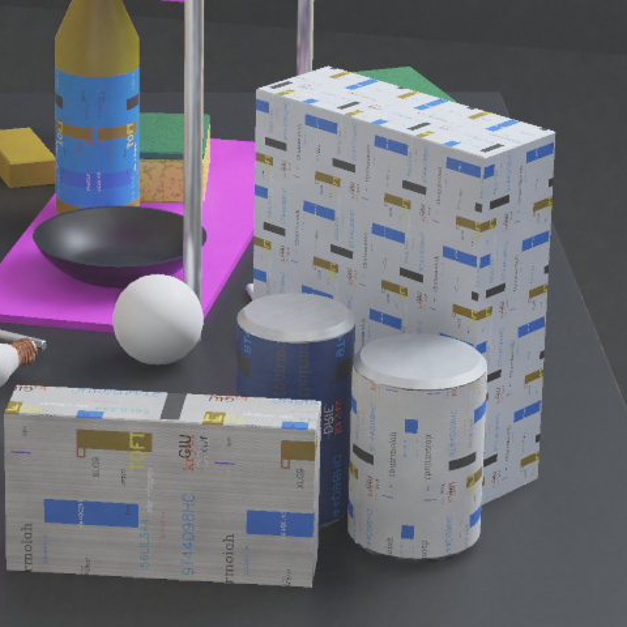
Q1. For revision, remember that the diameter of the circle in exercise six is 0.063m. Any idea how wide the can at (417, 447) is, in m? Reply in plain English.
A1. The can at (417, 447) measures 0.07m across.

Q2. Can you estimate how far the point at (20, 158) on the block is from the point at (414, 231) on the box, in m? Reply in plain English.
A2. The distance from the point at (414, 231) on the box to the point at (20, 158) on the block is 0.59m.

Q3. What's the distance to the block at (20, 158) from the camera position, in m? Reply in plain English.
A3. The distance from the camera to the block at (20, 158) is 2.37m.

